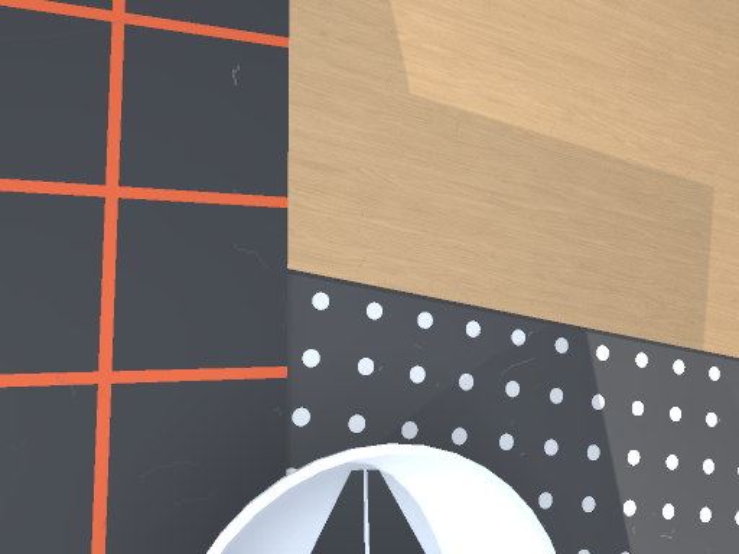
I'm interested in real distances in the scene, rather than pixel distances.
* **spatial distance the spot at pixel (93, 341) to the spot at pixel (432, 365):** 114 mm
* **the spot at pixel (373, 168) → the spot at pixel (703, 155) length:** 699 mm
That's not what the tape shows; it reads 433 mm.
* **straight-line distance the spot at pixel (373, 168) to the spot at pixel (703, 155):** 433 mm
